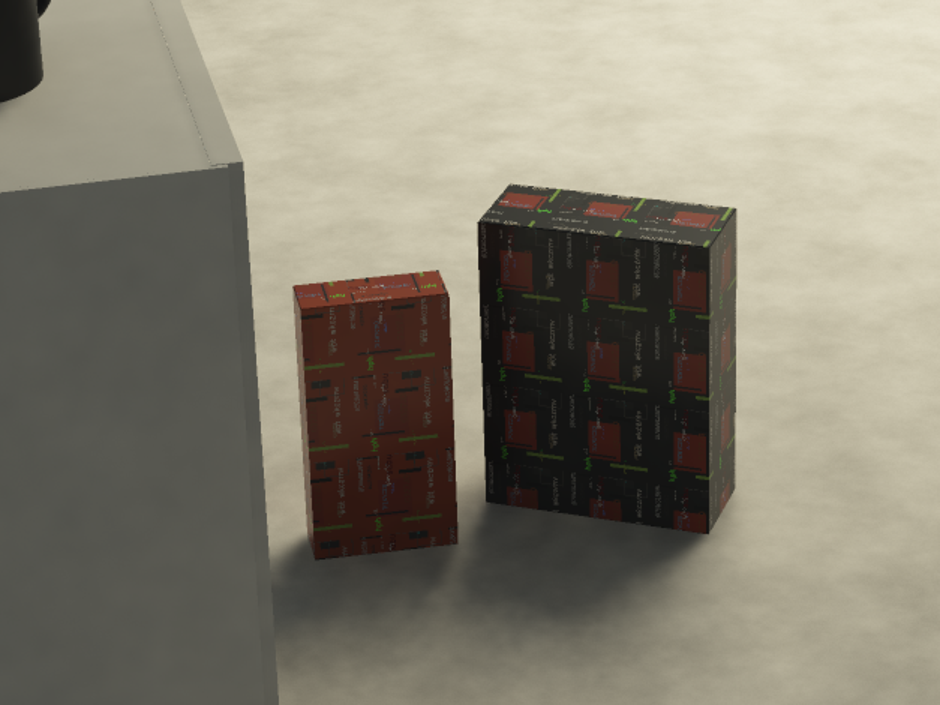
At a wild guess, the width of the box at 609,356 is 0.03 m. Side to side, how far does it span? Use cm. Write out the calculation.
Distance from the camera: about 218.0 cm
Edges: (482, 357), (736, 359)
Apparent span = sqrt((736 - 482)^2 + (359 - 357)^2) = 254 px
Focal length: about 3280 px
True span = distance from the camera * apparent span / focal length = 218.0 * 254 / 3280 = 16.9 cm
